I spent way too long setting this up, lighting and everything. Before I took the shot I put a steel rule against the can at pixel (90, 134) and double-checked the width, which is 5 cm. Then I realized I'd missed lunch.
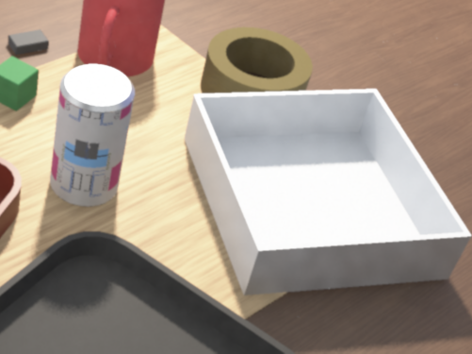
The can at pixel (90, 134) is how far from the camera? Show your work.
Actual span ≈ 5.0 cm (given)
Edges: (55, 129), (126, 141)
Span in pixels = √((126 − 55)² + (141 − 129)²) = 72 px
Focal length ≈ 930 px
Distance from the camera = focal length × actual span ÷ span in pixels = 930 × 5.0 ÷ 72 = 64.6 cm
